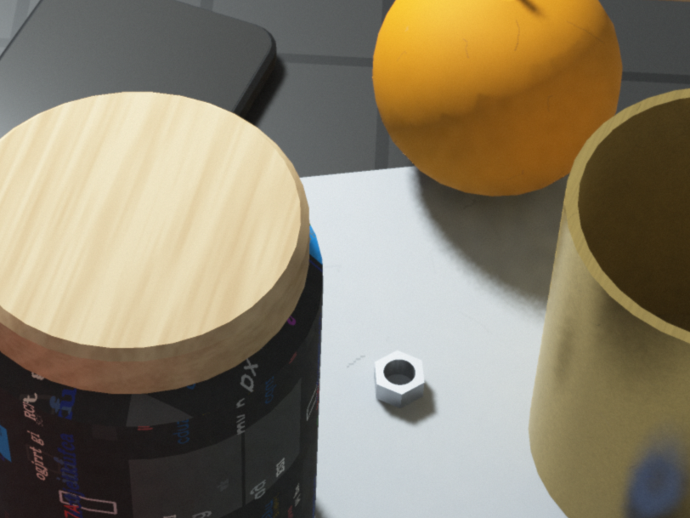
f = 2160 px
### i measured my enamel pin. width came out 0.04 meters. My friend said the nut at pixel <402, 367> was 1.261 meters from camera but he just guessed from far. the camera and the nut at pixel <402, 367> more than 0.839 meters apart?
no

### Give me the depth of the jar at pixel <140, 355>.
0.439 meters

